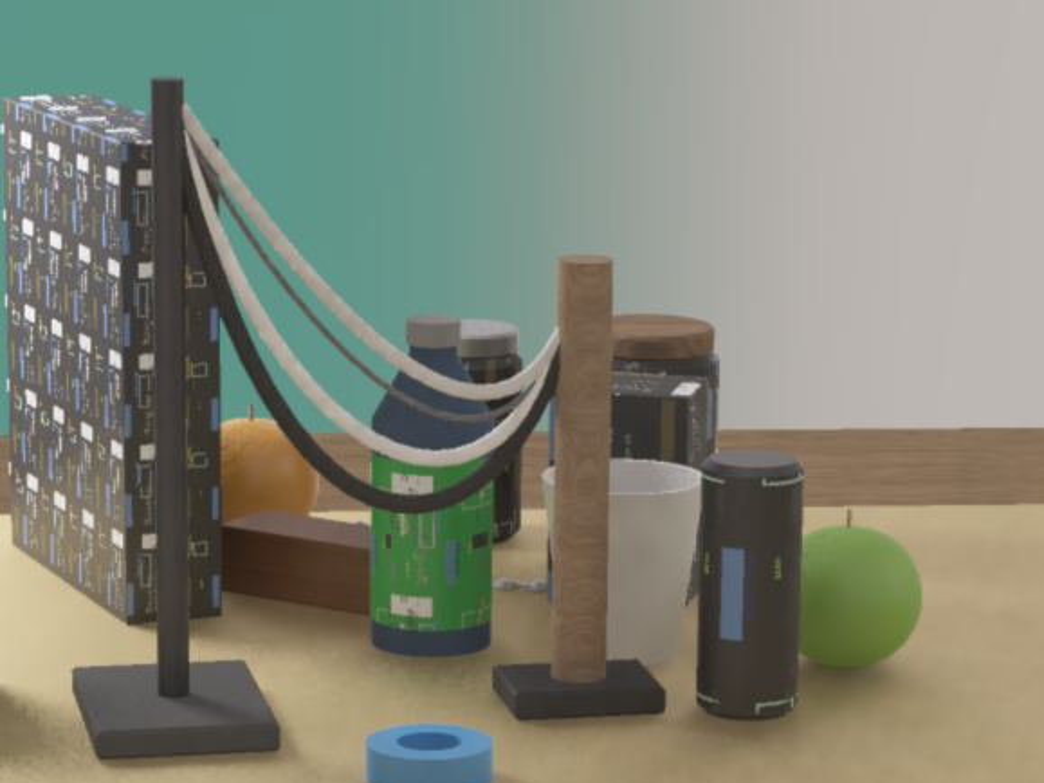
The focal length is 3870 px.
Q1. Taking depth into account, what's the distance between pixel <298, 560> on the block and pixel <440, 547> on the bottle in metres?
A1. roughly 0.14 m

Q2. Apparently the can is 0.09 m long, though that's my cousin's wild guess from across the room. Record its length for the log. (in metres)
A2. Approximately 0.14 m.

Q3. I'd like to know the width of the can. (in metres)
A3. My estimate is 0.05 m.

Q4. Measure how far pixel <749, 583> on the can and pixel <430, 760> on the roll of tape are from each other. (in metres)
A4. 0.22 m or so.

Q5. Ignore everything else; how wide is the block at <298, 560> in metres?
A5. Probably around 0.05 m.

